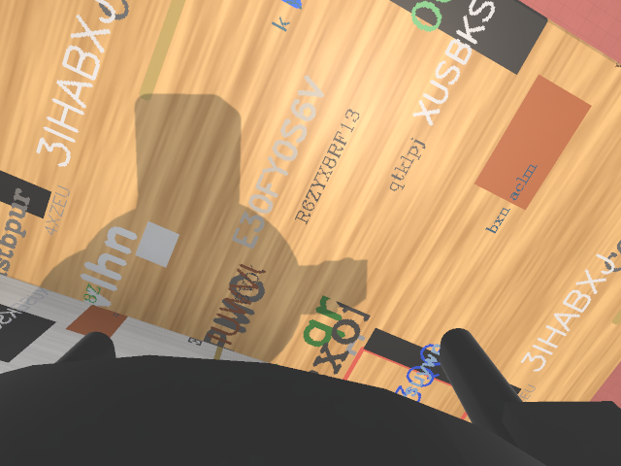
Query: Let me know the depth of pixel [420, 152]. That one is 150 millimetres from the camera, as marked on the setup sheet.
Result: The stated value is 150 millimetres.
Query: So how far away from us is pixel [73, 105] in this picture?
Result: The depth is 139 millimetres.
